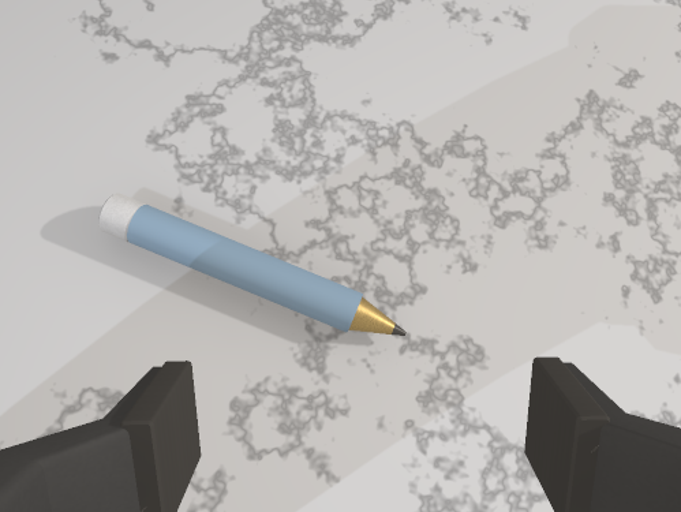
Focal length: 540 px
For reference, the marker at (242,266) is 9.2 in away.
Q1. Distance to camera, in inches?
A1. The camera is 9.2 in from the marker at (242,266).

